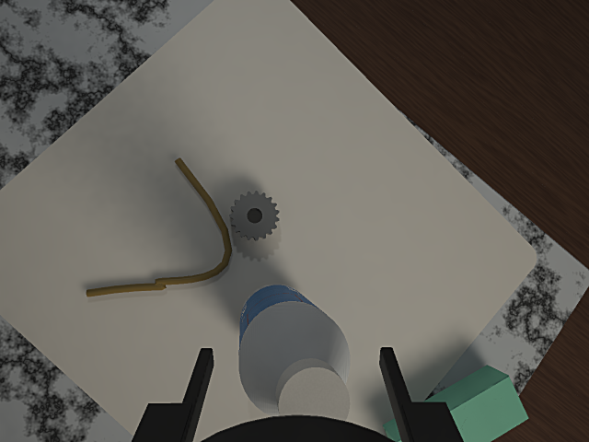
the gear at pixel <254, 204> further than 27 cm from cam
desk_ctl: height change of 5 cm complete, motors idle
Yes.
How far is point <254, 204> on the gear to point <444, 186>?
19 cm.
